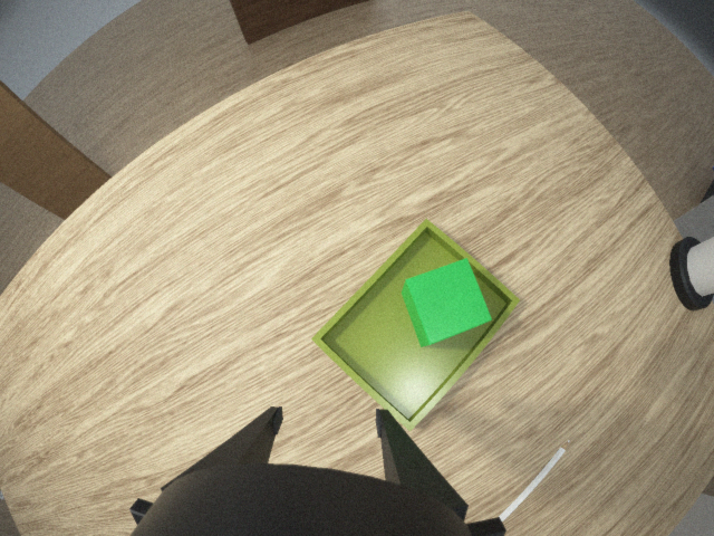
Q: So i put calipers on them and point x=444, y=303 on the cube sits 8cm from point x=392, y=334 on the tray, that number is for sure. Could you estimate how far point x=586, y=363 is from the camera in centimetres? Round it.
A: 30cm
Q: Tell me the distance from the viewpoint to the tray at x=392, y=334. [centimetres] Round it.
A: 33cm
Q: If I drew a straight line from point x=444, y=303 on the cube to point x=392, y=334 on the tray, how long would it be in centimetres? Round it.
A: 8cm
